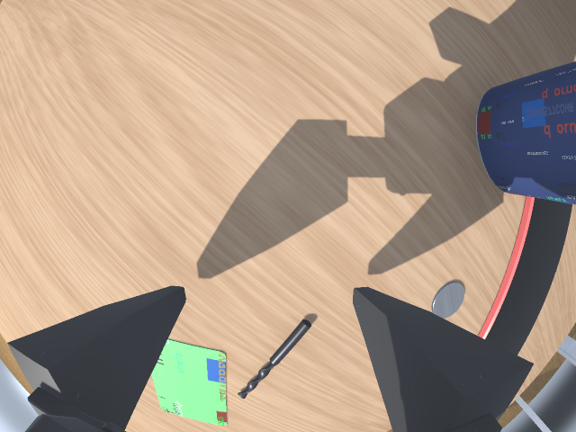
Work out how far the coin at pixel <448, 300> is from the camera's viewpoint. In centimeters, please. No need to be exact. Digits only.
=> 12
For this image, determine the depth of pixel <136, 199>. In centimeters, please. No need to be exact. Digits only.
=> 11
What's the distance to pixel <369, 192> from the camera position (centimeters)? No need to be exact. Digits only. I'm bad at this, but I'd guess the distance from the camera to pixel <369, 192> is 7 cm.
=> 11
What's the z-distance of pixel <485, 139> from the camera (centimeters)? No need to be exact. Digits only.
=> 10
